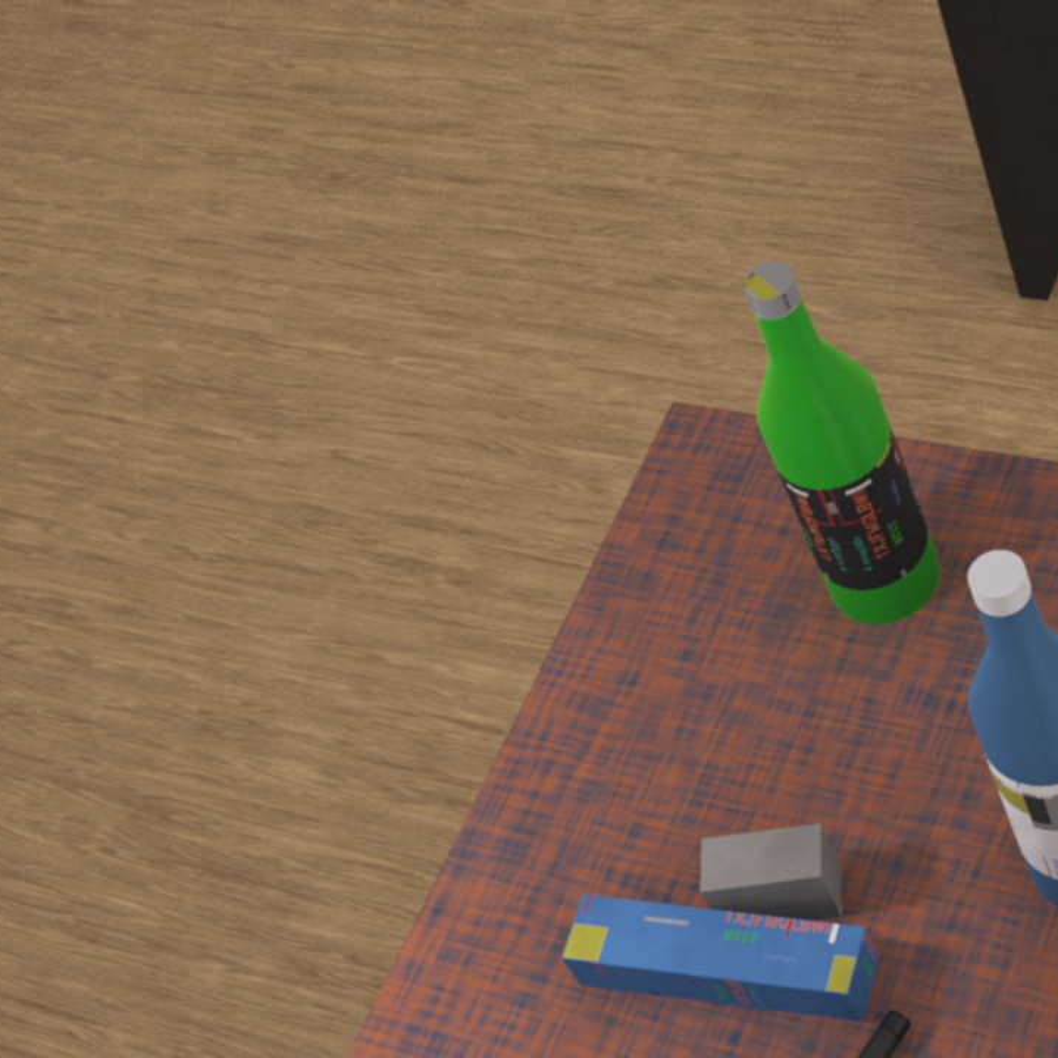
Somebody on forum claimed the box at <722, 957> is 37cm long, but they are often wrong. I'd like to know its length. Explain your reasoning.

Depth ≈ 152.5 cm
Endpoints: (569, 936), (873, 975)
Span in the image = √((873 - 569)² + (975 - 936)²) = 306 px
Focal length ≈ 2540 px
Real span = depth · span in the image / focal length = 152.5 · 306 / 2540 = 18.4 cm
